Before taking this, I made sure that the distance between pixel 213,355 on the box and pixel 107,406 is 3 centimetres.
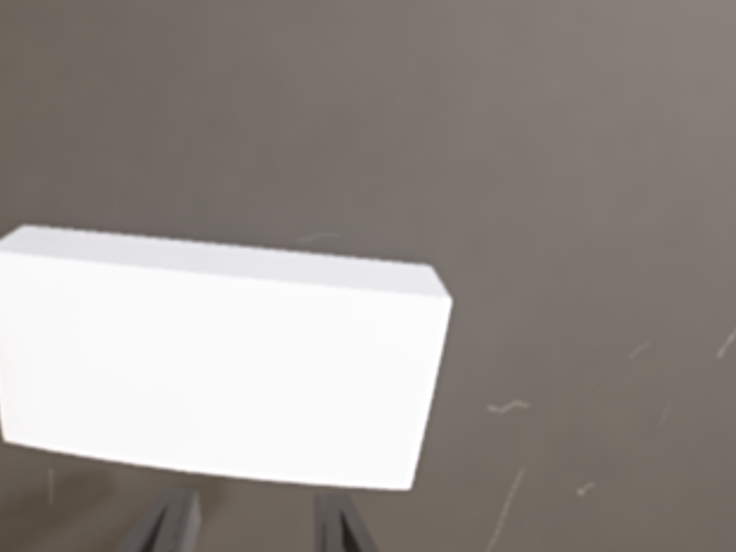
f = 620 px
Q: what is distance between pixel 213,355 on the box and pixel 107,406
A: 3 centimetres
